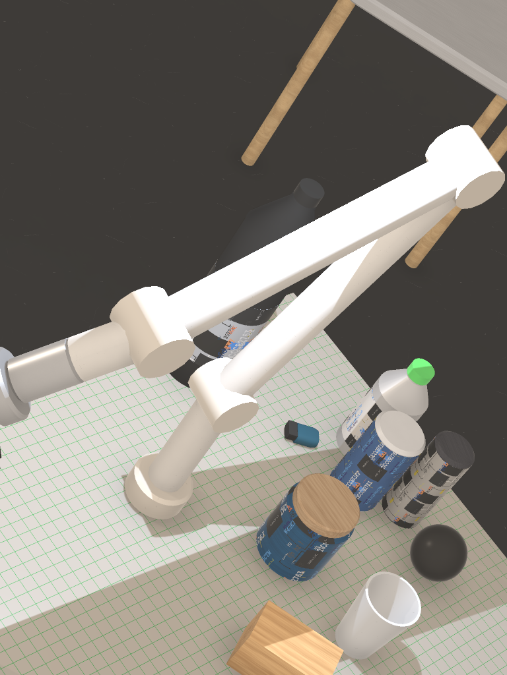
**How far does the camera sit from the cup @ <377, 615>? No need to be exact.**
6ft

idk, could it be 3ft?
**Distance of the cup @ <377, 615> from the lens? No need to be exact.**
6ft

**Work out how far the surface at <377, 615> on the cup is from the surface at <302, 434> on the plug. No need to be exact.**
1ft

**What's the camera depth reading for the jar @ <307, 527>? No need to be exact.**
6ft

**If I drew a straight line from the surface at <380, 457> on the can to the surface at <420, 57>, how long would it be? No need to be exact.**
7ft

